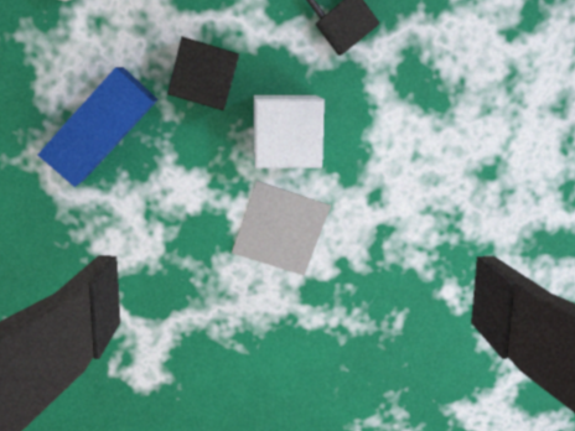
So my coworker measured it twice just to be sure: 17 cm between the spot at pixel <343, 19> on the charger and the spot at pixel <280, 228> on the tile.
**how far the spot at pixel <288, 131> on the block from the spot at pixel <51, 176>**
It comes to 19.6 cm.

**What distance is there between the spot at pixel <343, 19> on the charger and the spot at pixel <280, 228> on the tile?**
17 cm

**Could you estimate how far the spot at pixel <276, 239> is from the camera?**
The camera is 47.6 cm from the spot at pixel <276, 239>.

